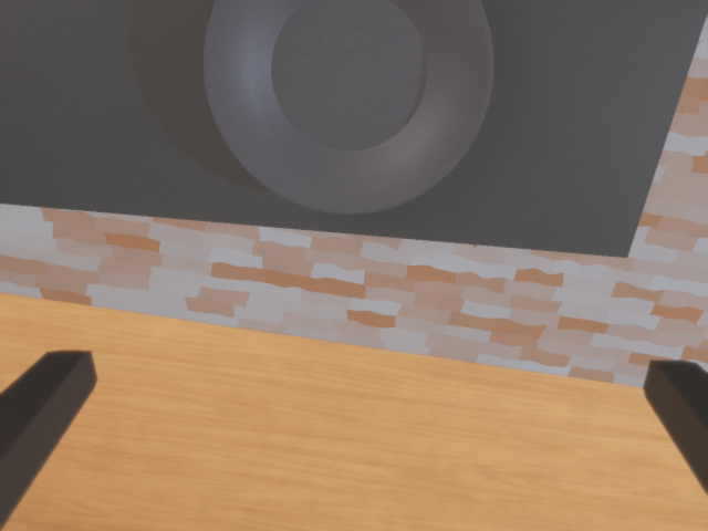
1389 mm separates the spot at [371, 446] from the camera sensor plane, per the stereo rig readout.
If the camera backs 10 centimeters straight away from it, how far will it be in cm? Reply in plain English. Going by the figure you gave, it's 148.9 centimeters.
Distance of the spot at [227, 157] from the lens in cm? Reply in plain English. 35.2 centimeters from the camera.
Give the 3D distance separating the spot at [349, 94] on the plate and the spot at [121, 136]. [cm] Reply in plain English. I get 13.6 centimeters.
